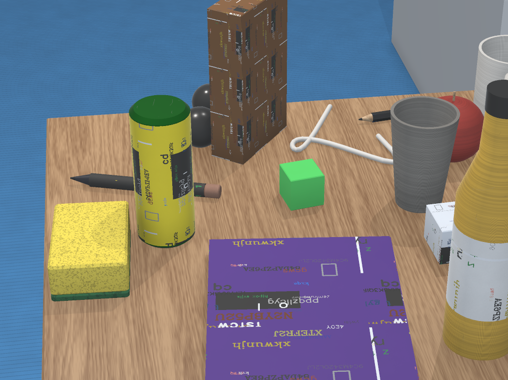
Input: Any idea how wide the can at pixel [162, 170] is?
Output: about 5.2 centimetres
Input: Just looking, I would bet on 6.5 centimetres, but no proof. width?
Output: about 5.2 centimetres
